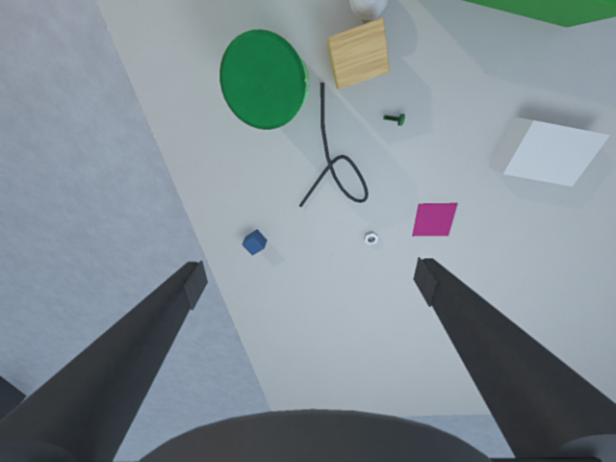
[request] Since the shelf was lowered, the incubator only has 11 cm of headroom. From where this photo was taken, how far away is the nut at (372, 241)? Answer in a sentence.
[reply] Measured from the camera, the nut at (372, 241) is 40.9 cm away.
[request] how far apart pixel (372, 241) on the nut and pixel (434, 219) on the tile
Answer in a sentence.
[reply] Taking depth into account, pixel (372, 241) on the nut and pixel (434, 219) on the tile are 9.9 cm apart.
